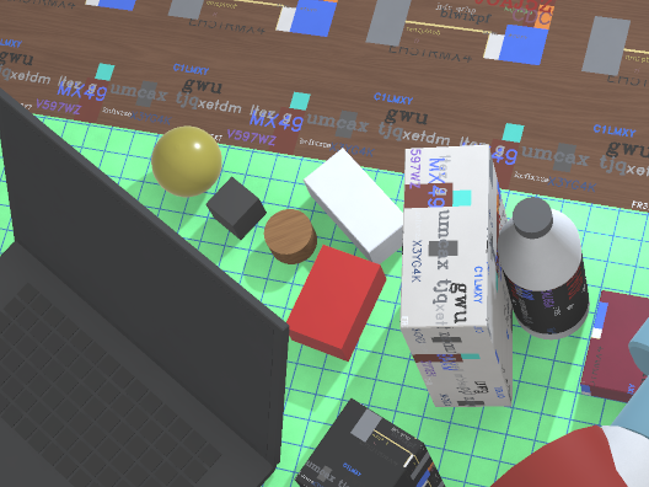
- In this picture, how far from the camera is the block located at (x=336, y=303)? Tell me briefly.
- Roughly 5.3 feet from the viewpoint.
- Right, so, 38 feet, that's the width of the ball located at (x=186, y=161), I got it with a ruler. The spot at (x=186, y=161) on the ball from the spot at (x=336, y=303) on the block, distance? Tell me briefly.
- roughly 0.6 feet
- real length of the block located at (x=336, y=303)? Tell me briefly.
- Around 0.3 feet, longest side.
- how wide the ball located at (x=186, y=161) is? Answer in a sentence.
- About 0.2 feet, going by the photo. Is 38 feet a typo?
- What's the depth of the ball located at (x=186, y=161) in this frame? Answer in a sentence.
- Its depth is about 5.5 feet.
